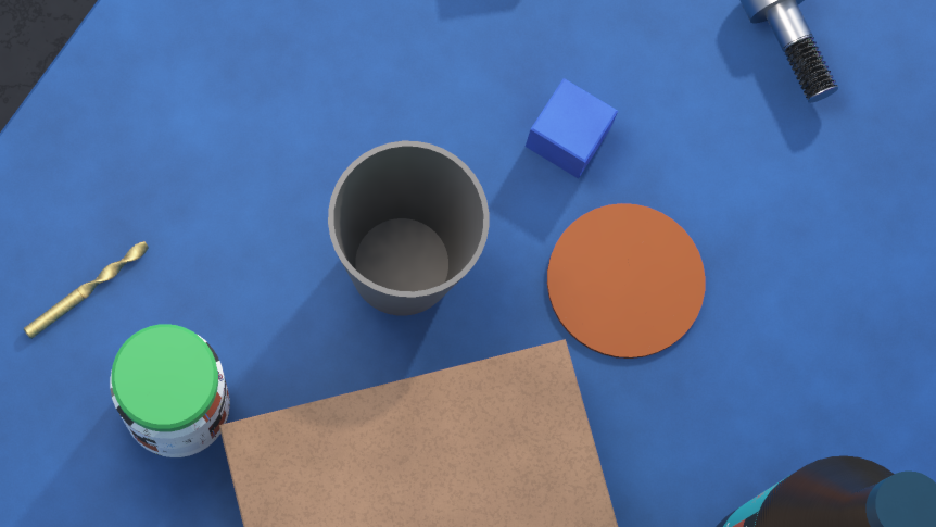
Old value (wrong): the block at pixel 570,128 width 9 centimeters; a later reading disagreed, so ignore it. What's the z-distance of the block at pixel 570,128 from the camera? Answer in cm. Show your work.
Physical size ≈ 3.7 cm
Opposite edges: (543, 111), (598, 145)
Apparent size = √((598 − 543)² + (145 − 111)²) = 65 px
Focal length ≈ 2150 px
Depth = focal length × physical size ÷ apparent size = 2150 × 3.7 ÷ 65 = 122.4 cm
